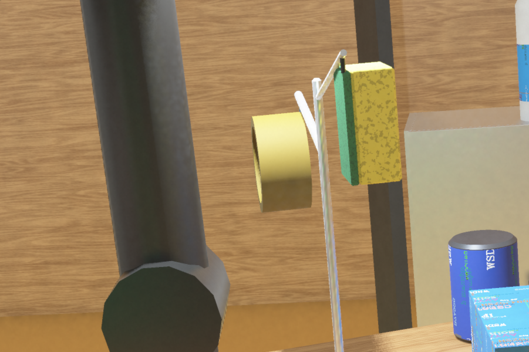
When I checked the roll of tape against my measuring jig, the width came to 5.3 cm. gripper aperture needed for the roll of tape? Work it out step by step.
Actual span = 5.3 cm (from the question)
Answer: 5.3 cm
